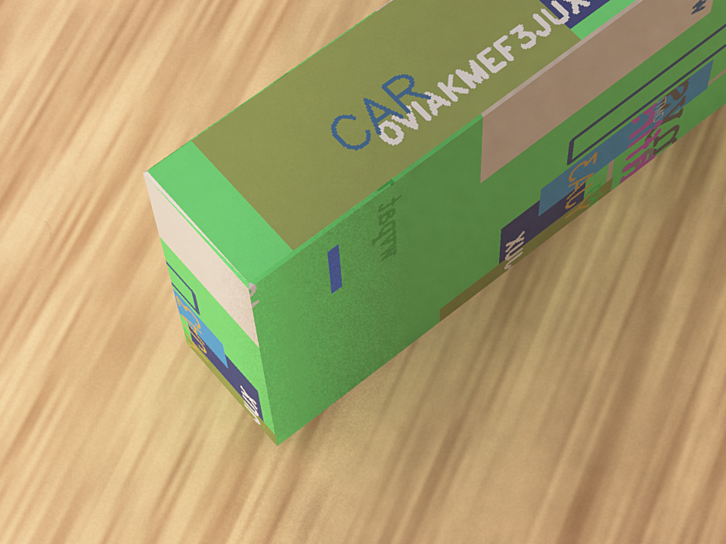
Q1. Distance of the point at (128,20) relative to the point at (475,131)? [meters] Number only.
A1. 0.169

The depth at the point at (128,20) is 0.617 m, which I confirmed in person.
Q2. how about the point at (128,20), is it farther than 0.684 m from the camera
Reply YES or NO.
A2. NO

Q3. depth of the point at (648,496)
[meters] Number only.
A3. 0.54

